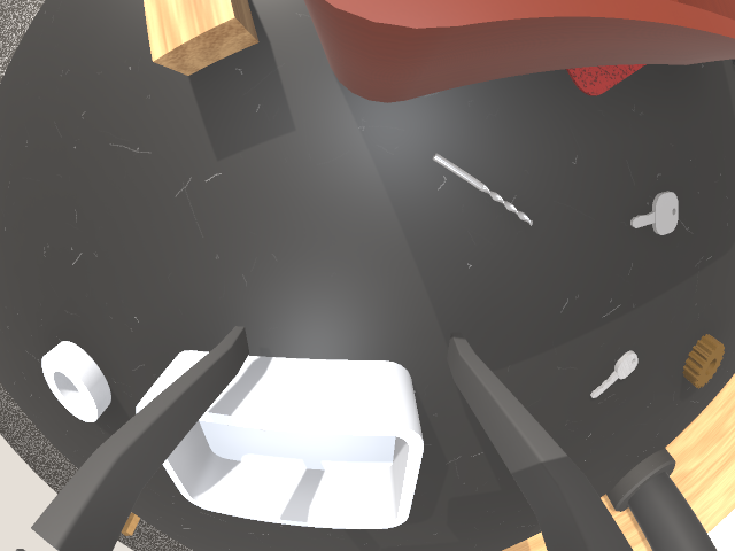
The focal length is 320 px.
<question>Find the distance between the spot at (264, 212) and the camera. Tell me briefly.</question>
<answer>The depth is 129 millimeters.</answer>
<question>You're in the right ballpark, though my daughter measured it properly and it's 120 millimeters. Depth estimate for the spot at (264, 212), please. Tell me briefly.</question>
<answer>No need to estimate: it's 120 millimeters.</answer>
